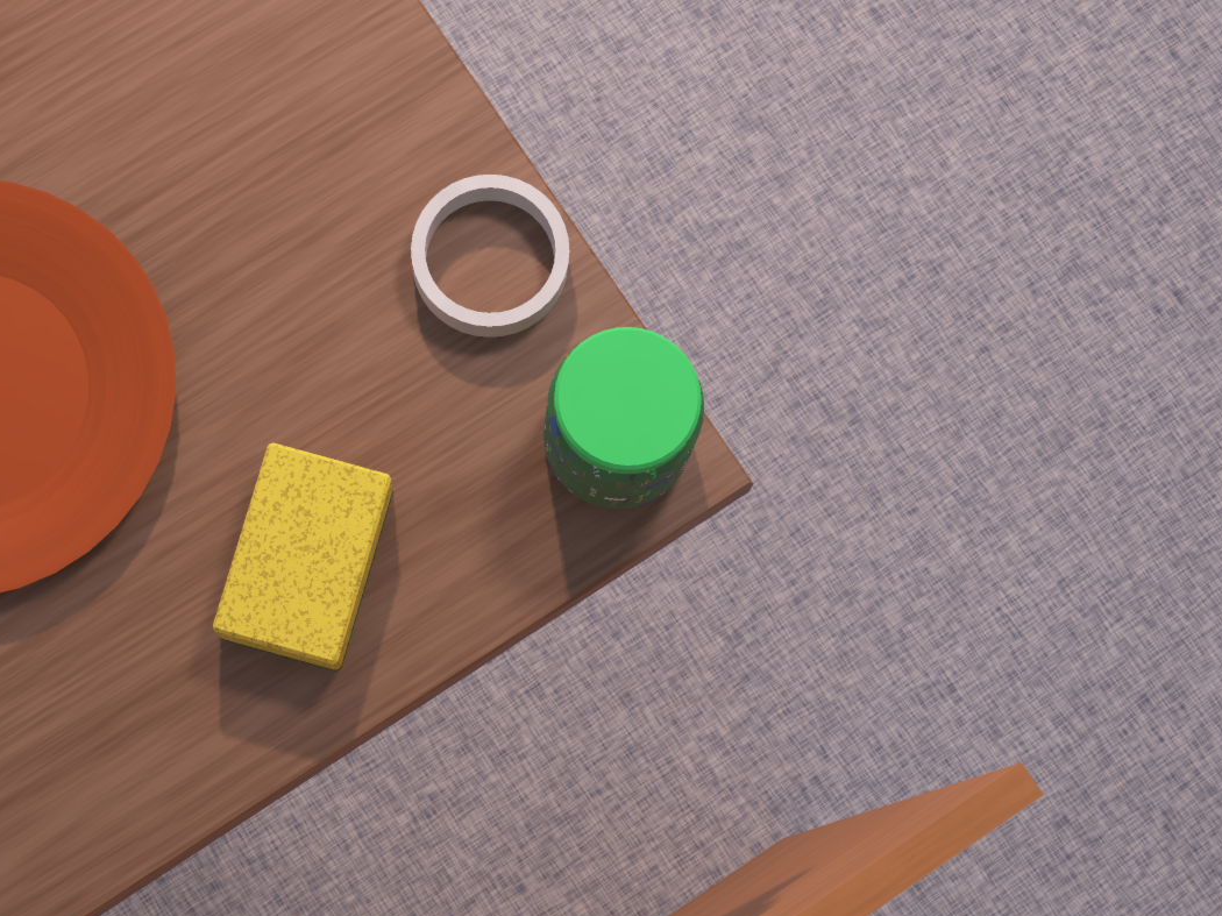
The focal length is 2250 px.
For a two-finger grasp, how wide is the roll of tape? around 0.09 m
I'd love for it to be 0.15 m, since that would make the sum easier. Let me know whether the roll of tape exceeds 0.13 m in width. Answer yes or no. no
